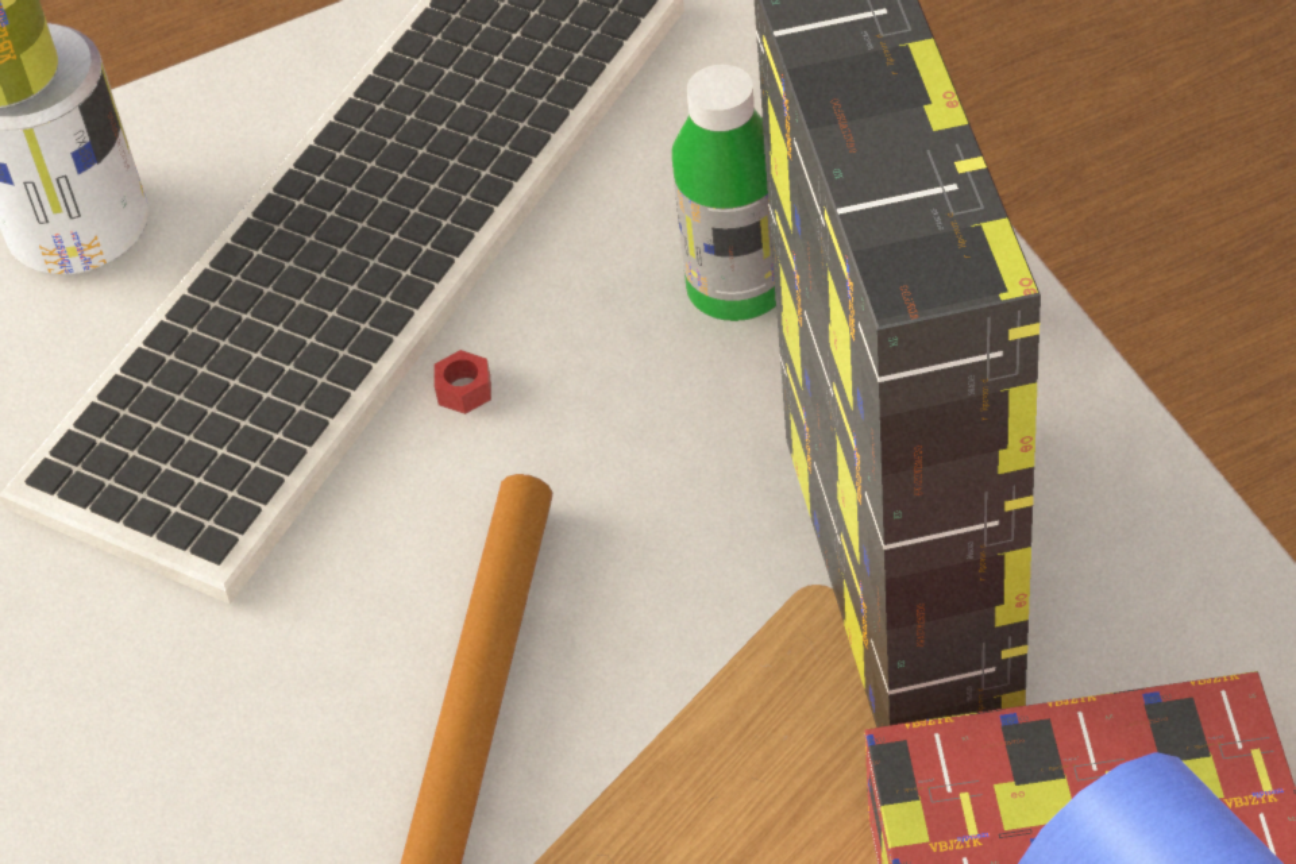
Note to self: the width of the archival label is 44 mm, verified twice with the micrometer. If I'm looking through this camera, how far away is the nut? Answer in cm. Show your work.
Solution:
Actual size ≈ 2.6 cm
Edge pixels: (434, 383), (490, 380)
Size in the image = √((490 - 434)² + (383 - 380)²) = 56 px
Focal length ≈ 2730 px
Distance = focal length × actual size / size in the image = 2730 × 2.6 / 56 = 126.8 cm
